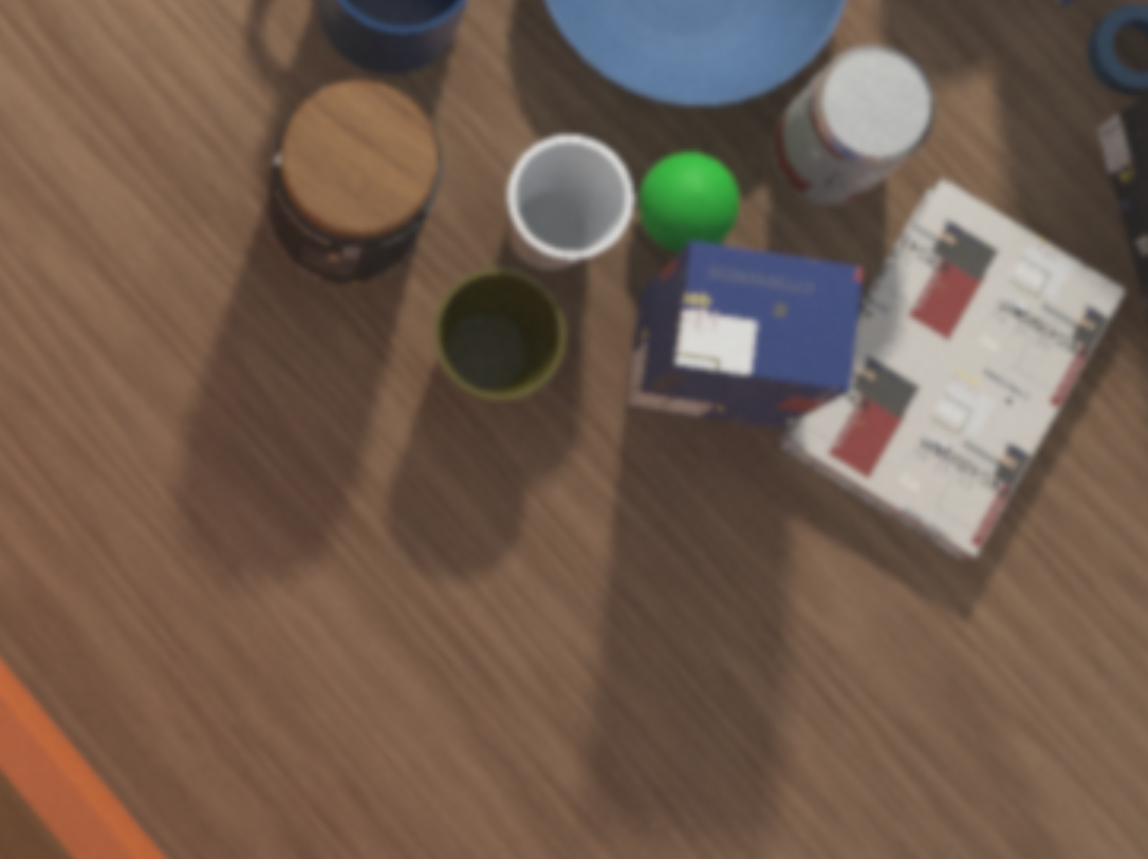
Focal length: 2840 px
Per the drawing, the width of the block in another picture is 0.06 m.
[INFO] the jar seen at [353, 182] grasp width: 0.08 m.
